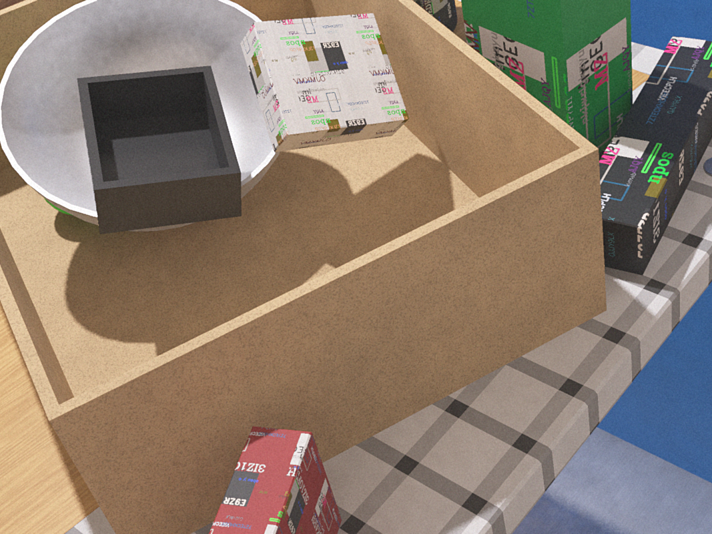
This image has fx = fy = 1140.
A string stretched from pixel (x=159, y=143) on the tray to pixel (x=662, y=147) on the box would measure 0.312 meters.
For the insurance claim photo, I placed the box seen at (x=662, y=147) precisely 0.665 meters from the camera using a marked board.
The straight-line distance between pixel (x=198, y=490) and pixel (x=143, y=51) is 0.333 meters.
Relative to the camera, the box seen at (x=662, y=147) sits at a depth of 0.665 meters.
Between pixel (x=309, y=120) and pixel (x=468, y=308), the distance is 0.16 meters.
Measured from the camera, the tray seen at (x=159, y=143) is 0.682 meters away.
